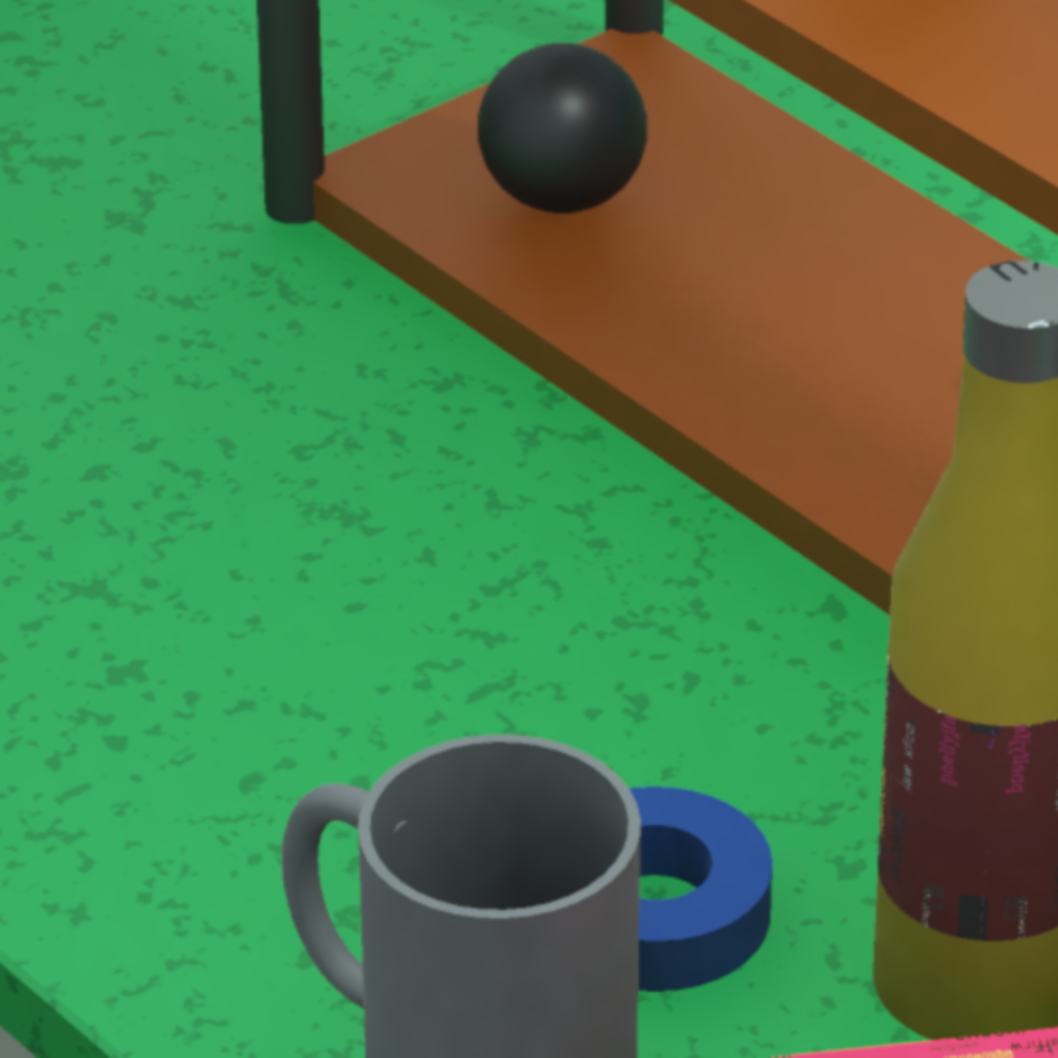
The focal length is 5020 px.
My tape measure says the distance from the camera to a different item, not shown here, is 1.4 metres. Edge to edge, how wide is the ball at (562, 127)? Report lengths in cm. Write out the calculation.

Depth ≈ 165.4 cm
Edge pixels: (478, 128), (645, 128)
Size in the image = 645 - 478 = 167 px
Physical size = depth * size in the image / focal length = 165.4 * 167 / 5020 = 5.5 cm
